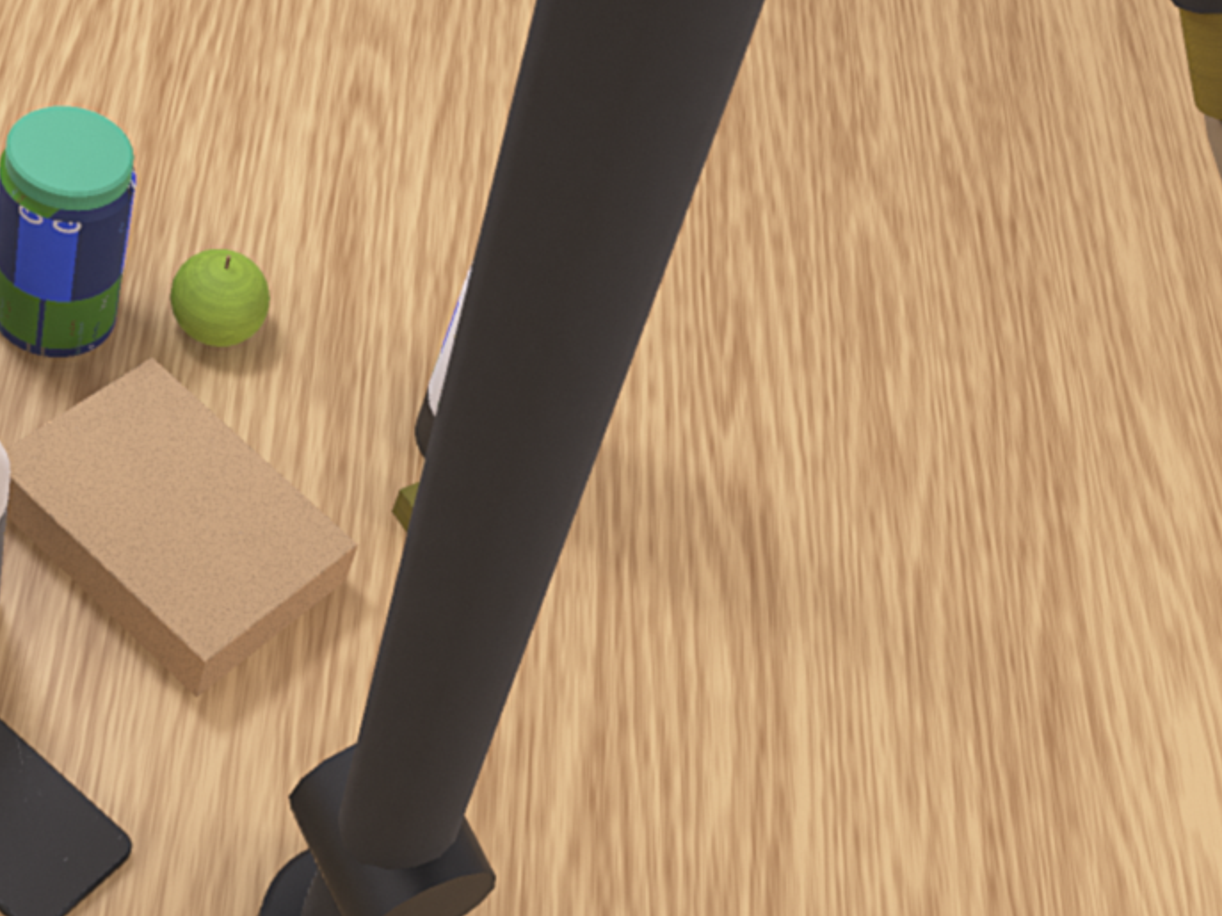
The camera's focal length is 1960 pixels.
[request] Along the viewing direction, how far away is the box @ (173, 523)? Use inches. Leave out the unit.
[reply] 43.2
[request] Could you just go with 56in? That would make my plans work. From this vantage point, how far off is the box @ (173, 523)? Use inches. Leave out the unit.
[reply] 43.2
